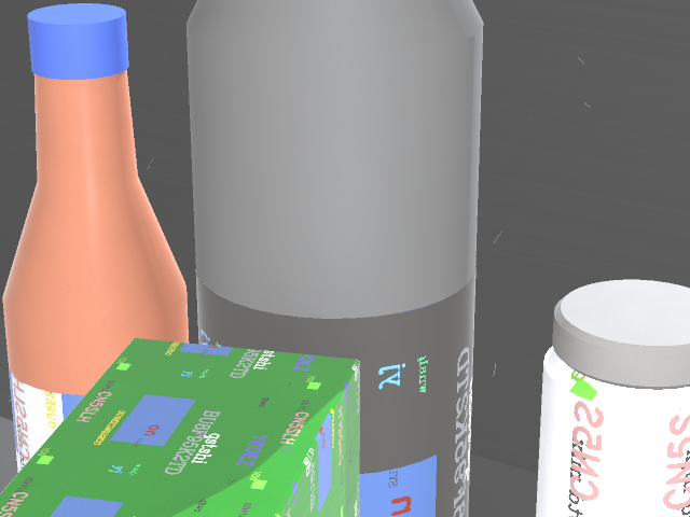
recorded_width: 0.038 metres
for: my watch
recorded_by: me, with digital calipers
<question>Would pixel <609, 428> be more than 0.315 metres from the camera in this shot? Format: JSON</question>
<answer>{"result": true}</answer>
